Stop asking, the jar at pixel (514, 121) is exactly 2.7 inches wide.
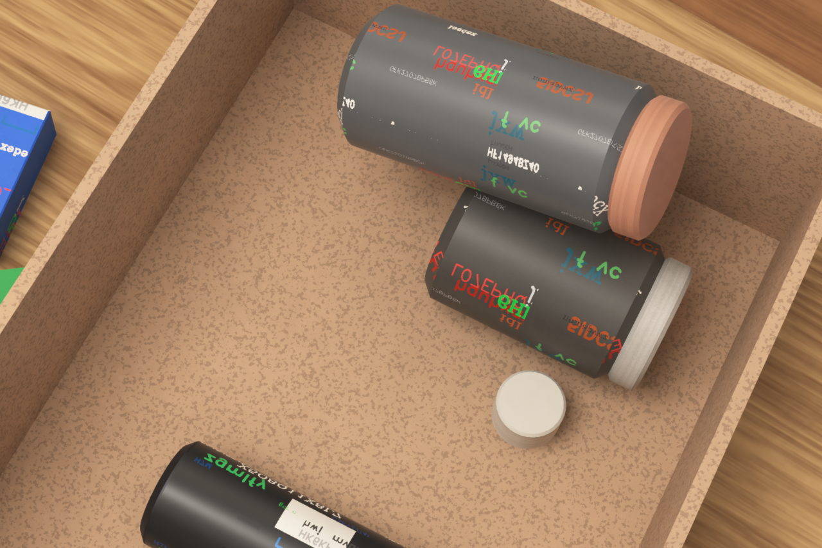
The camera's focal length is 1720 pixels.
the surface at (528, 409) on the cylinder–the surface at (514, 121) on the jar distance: 5.8 inches
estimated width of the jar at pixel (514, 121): 2.7 inches
